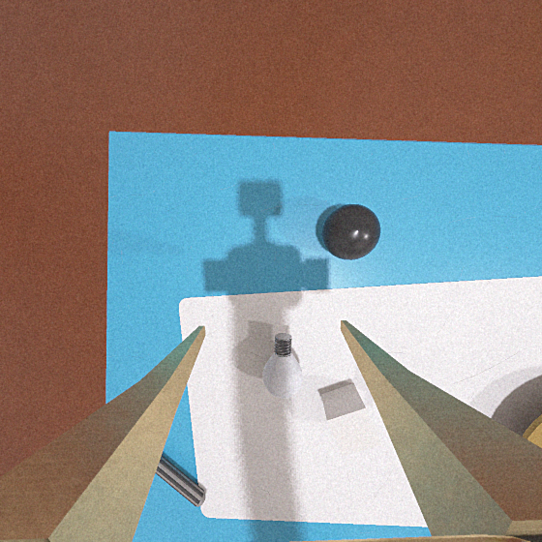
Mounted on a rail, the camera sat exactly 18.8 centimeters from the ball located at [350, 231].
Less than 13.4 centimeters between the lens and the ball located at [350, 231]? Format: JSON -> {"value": false}
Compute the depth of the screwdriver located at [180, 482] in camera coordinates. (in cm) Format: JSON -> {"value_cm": 27}
